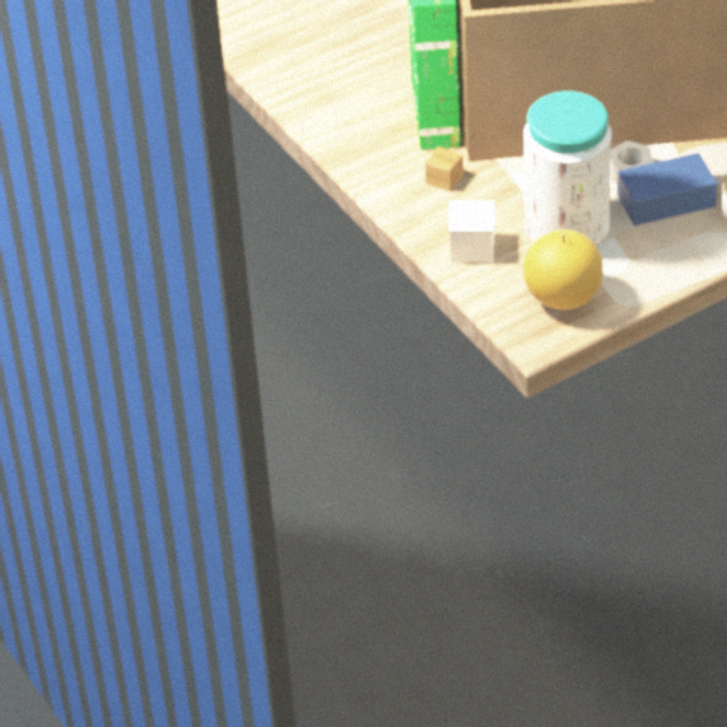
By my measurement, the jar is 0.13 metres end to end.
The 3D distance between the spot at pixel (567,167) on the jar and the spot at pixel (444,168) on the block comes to 0.18 metres.
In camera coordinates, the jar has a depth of 2.59 metres.
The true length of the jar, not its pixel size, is 0.13 metres.
